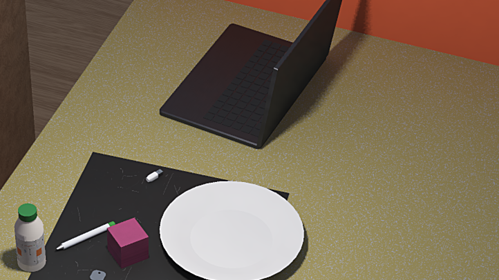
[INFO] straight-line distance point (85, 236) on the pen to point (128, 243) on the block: 0.1 m.
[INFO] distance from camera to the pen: 2.44 m.
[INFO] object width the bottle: 0.05 m.
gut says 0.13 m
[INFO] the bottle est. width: 0.05 m.
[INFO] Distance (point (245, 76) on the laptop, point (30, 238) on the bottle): 0.62 m.
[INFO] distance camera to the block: 2.37 m.
